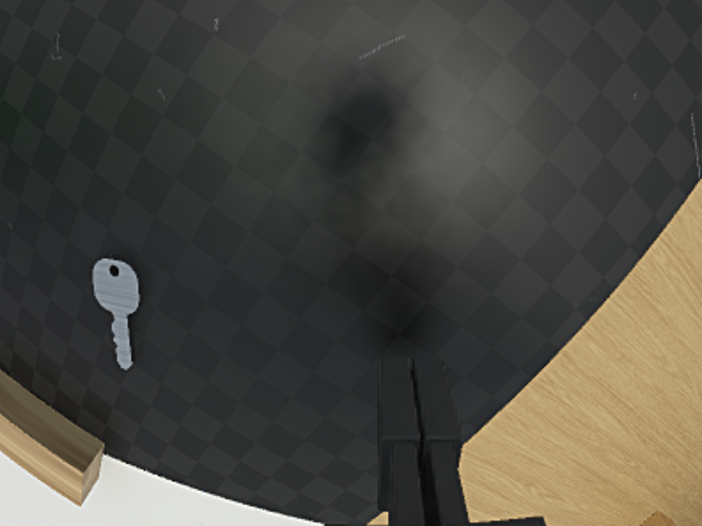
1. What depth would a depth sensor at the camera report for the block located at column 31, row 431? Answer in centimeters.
~13 centimeters
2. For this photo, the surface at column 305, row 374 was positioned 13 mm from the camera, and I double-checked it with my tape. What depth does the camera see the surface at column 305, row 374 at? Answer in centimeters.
About 13.2 centimeters, going by the photo. Is 13 mm a typo?
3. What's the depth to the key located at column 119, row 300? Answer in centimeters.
~12.3 centimeters
